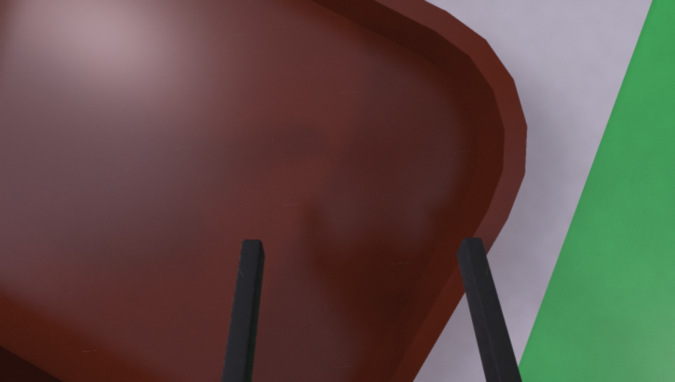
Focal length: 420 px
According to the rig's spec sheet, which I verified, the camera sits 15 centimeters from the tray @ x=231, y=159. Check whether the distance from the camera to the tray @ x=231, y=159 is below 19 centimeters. yes
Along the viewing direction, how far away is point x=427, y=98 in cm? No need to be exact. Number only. 14
